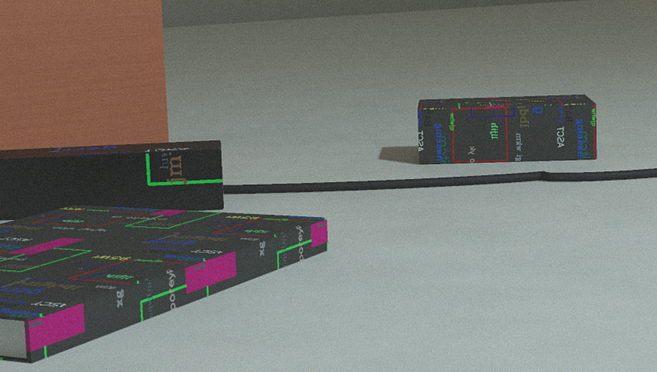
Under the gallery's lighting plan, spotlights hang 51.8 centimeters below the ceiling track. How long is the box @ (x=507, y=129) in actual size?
12 centimeters.
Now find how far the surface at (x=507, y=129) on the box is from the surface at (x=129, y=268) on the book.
About 45.7 centimeters.
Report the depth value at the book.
Close to 59.5 centimeters.
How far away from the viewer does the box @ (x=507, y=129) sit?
It's 99.8 centimeters away.
